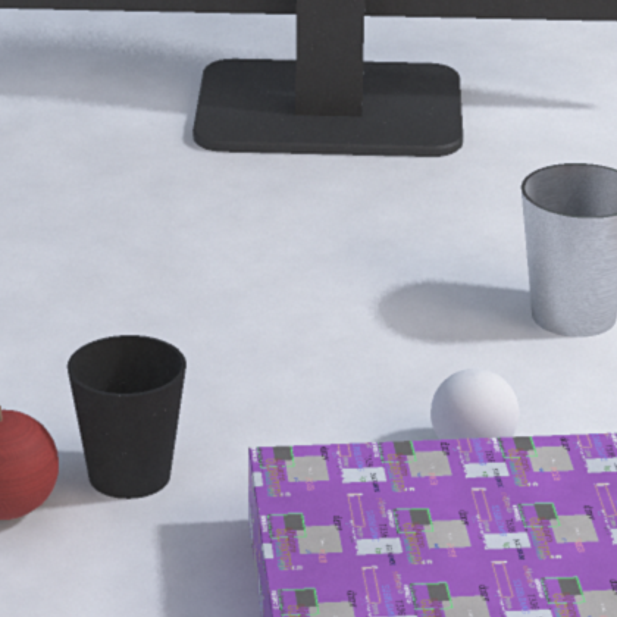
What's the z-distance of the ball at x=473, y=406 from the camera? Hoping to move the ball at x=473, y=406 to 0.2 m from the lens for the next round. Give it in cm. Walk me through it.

Physical span ≈ 5.5 cm
Edges: (431, 403), (517, 403)
Apparent span = 517 - 431 = 86 px
Focal length ≈ 2450 px
Distance = focal length × physical span / apparent span = 2450 × 5.5 / 86 = 156.7 cm
